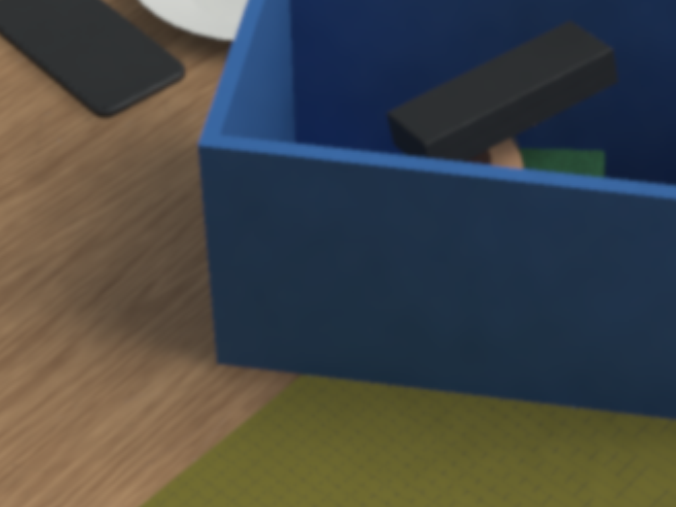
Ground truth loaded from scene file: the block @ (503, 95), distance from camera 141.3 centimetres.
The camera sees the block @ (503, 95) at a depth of 141.3 centimetres.
